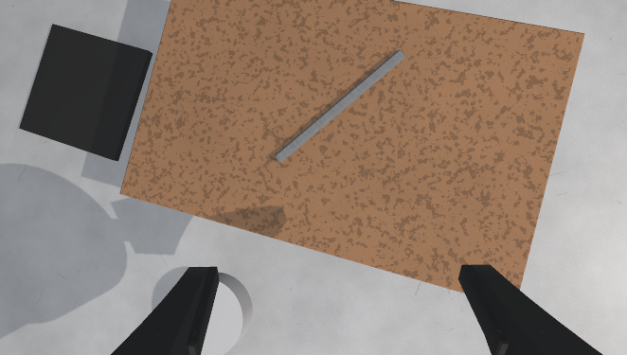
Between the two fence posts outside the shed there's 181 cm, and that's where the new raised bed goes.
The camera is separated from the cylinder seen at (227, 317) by 25 cm.
